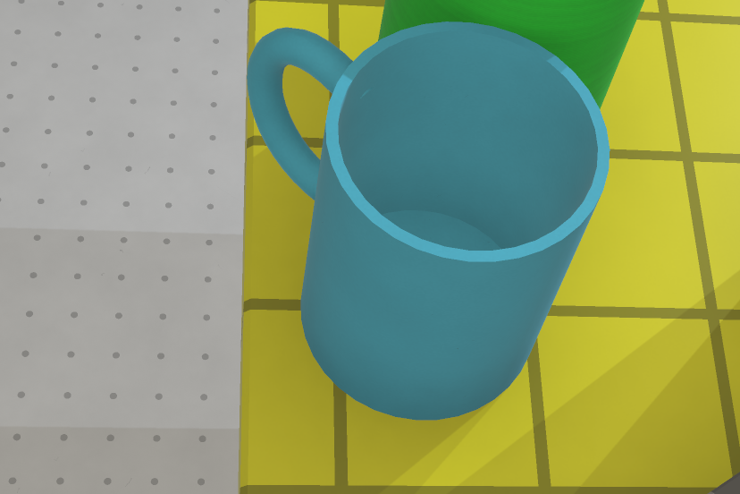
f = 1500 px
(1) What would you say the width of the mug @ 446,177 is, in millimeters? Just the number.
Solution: 82
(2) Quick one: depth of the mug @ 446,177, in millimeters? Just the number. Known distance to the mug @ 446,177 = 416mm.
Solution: 416
